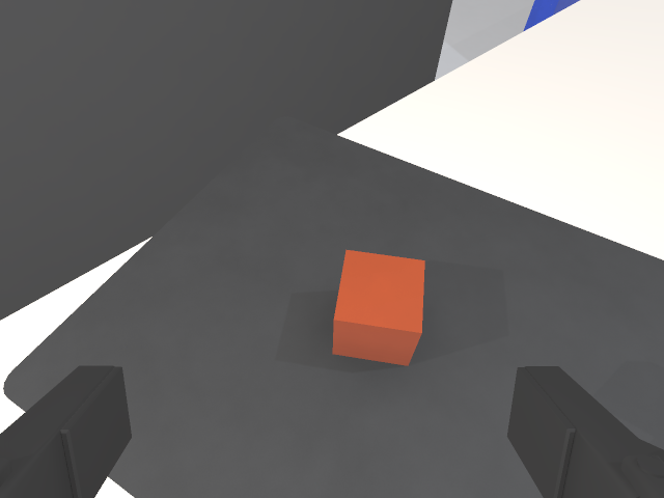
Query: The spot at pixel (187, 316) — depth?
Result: It's about 0.307 m away.
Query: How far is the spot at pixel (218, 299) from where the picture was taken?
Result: Somewhere near 0.316 m.
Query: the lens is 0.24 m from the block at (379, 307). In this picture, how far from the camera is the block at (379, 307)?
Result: The stated value is 0.24 m.
